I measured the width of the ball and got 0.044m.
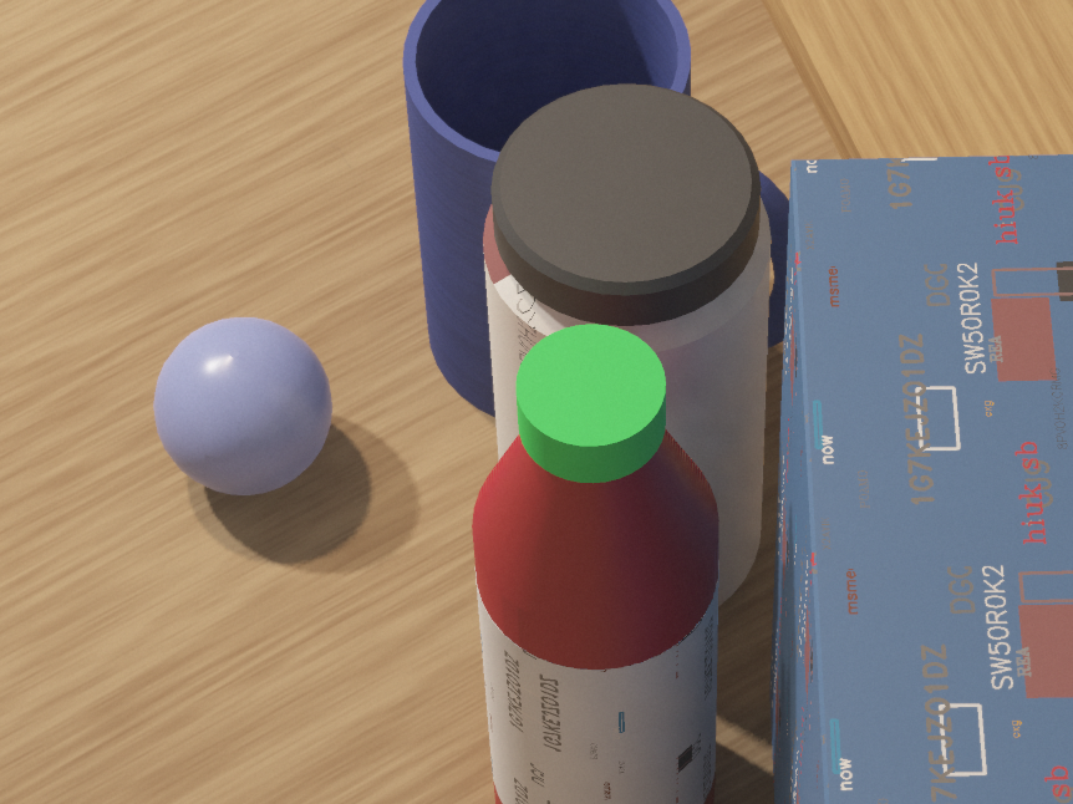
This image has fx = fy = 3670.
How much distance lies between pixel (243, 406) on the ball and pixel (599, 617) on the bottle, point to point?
0.162m

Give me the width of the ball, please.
0.044m

